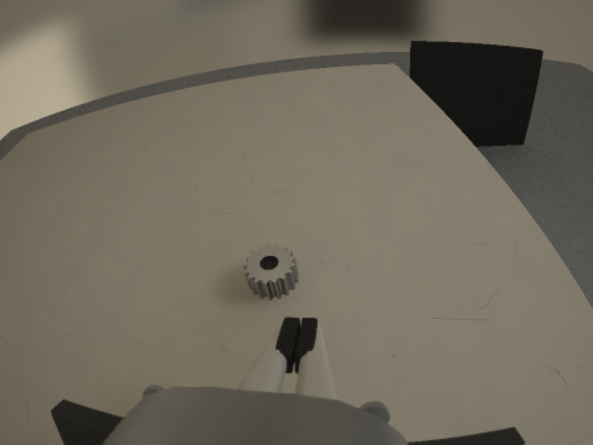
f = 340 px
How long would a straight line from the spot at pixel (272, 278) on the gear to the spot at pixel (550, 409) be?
Around 17.1 cm.

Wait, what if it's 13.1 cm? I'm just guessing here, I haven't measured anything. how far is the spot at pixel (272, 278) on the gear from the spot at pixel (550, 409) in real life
Around 17.1 cm.

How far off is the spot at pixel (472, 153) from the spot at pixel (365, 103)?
Around 16.1 cm.

